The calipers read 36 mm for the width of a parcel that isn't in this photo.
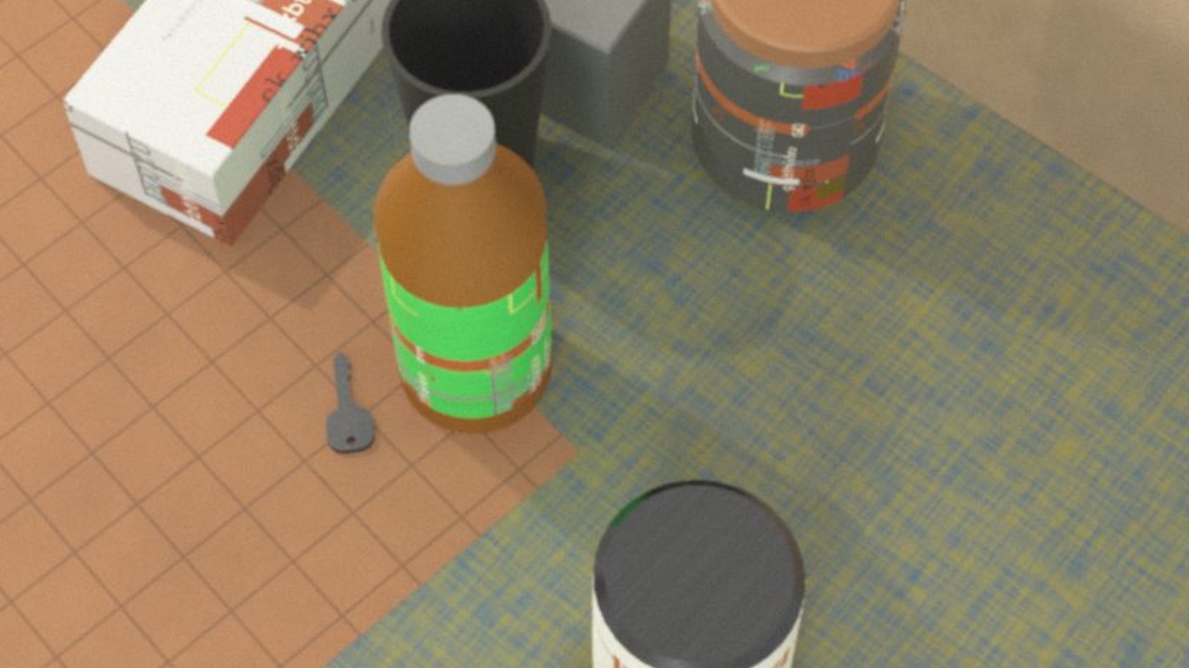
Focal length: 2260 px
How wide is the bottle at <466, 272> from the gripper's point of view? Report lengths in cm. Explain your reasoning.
Depth ≈ 84.7 cm
Endpoints: (383, 268), (548, 260)
Apparent size = sqrt((548 - 383)^2 + (268 - 260)^2) = 165 px
Physical size = depth * apparent size / focal length = 84.7 * 165 / 2260 = 6.2 cm
